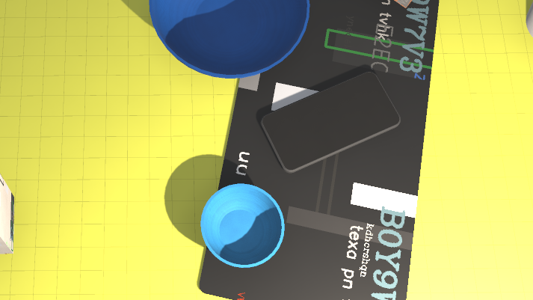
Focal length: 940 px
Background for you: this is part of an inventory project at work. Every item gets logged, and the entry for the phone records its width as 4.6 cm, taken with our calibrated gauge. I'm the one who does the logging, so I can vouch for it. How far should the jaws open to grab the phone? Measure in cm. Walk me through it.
Real size ≈ 4.6 cm (your figure)
There's nothing to calculate: the width is 4.6 cm.
